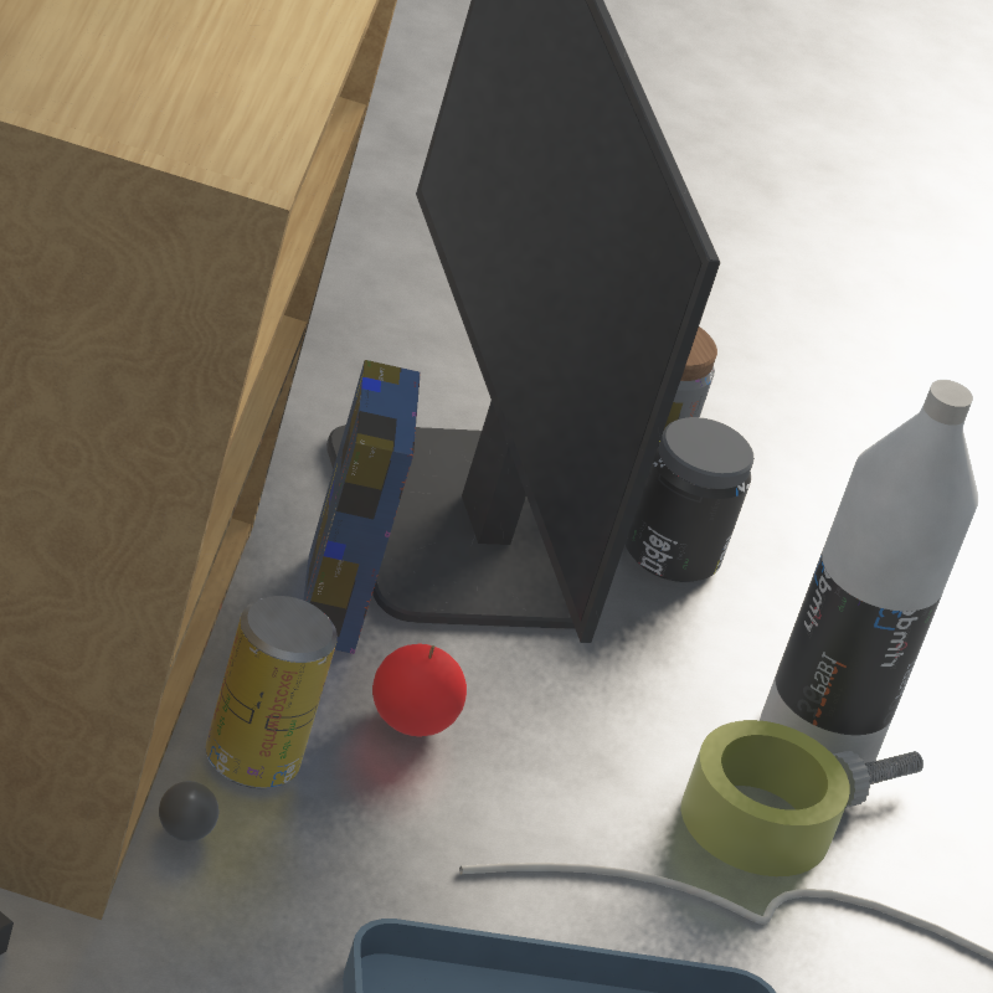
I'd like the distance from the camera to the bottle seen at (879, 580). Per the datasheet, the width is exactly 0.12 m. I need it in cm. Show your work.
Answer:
Actual size = 12.0 cm (as stated)
Opposite edges: (825, 540), (945, 588)
Size in pixels = √((945 - 825)² + (588 - 540)²) = 129 px
Focal length ≈ 4450 px
Distance = focal length × actual size / size in pixels = 4450 × 12.0 / 129 = 414.0 cm
